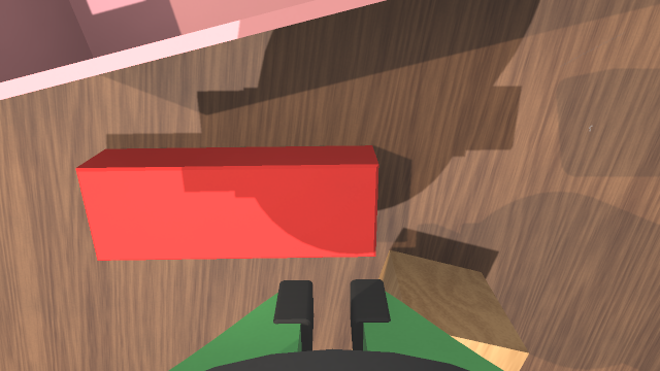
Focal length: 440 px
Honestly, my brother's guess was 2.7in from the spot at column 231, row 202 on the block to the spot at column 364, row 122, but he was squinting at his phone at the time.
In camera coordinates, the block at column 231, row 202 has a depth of 5.9in.
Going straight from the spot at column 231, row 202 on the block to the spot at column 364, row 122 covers 2.2in.
